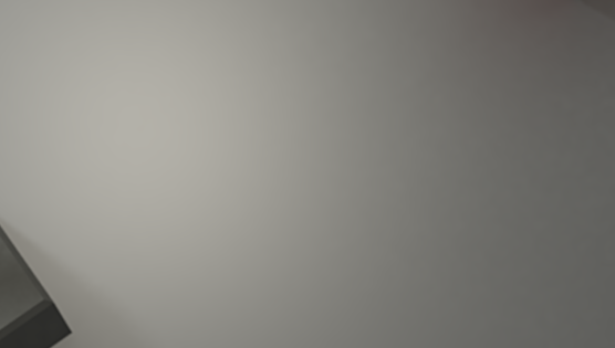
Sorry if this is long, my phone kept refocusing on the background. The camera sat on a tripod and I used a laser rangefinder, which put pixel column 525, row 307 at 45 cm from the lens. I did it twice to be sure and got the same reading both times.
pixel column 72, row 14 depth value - 47.9 cm
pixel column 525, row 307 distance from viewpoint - 45 cm
